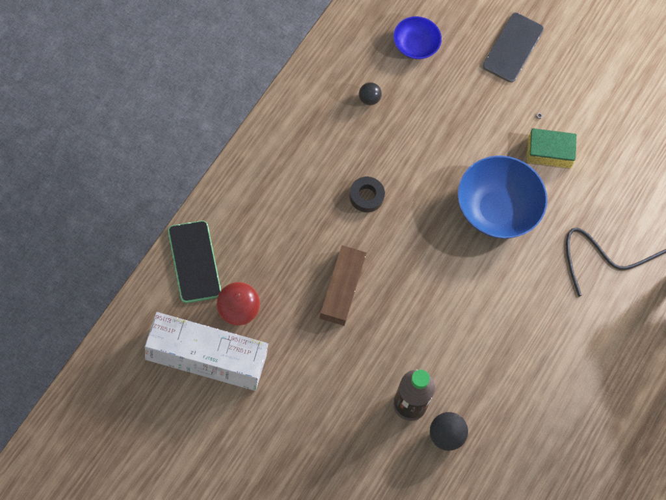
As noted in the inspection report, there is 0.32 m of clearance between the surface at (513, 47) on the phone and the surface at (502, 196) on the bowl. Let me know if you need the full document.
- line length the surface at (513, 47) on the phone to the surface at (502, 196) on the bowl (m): 0.32
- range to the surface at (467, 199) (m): 3.21
